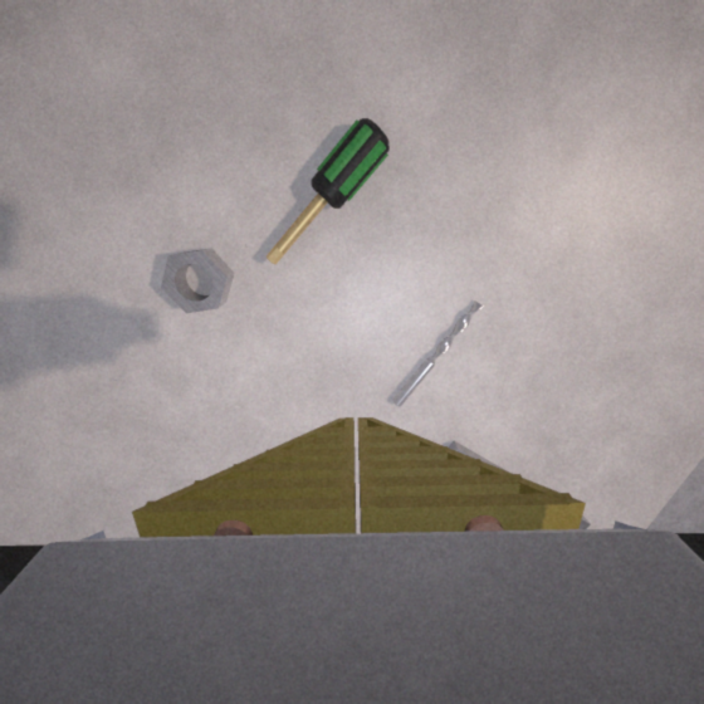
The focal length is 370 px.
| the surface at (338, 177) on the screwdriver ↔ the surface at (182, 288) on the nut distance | 13 cm |
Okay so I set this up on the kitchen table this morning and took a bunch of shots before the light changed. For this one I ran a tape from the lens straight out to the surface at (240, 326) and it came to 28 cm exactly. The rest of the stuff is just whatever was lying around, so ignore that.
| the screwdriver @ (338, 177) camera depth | 23 cm |
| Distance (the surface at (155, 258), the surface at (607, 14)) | 32 cm |
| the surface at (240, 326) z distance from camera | 28 cm |
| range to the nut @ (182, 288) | 26 cm |
